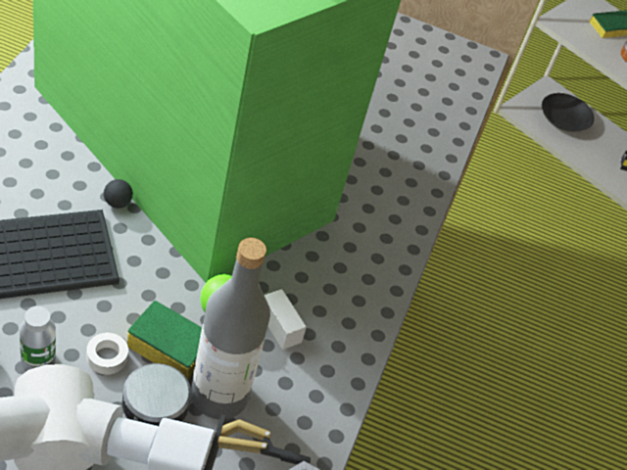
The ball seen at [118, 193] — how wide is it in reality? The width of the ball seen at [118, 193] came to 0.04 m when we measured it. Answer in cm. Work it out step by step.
True span = 4.0 cm (given)
There's nothing to calculate: the width is 4.0 cm.
